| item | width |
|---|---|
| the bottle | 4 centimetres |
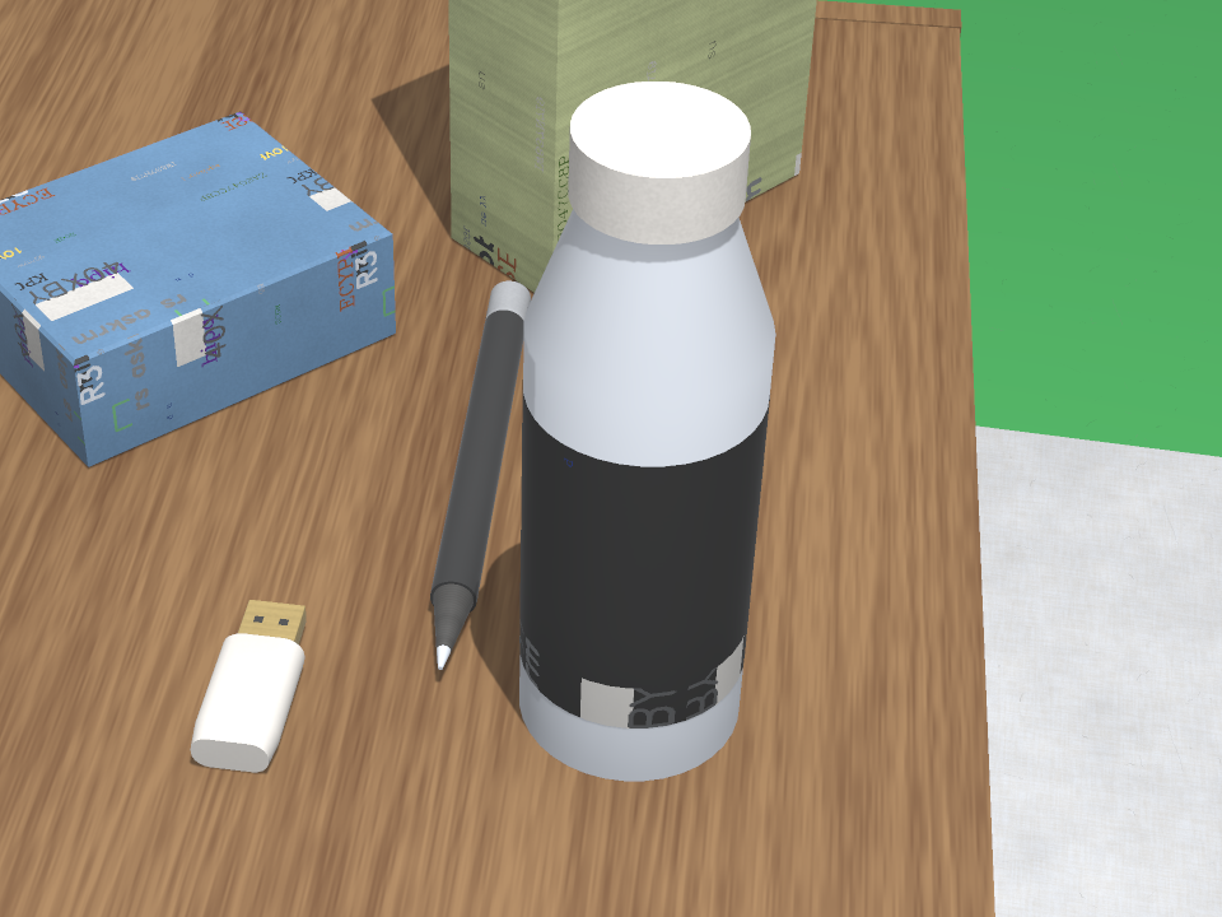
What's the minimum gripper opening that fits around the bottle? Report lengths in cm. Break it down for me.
Actual size: about 4.0 cm (your figure)
No estimate is needed, so the answer is 4.0 cm.
